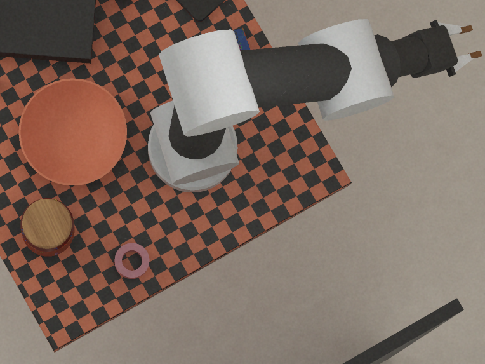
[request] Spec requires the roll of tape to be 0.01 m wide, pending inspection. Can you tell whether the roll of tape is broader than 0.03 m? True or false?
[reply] true
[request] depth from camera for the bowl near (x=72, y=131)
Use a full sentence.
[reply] Along the camera's viewing axis, the bowl near (x=72, y=131) is 4.1 m out.
